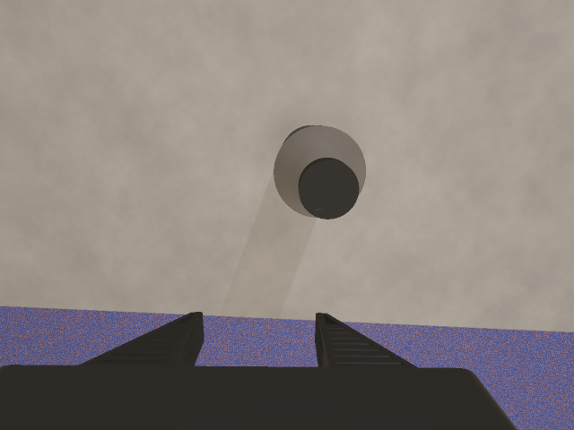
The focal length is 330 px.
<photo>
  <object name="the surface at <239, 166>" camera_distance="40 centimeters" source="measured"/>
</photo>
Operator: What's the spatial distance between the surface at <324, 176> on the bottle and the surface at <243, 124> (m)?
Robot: 0.233 metres
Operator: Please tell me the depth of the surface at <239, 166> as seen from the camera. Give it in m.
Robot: 0.4 metres
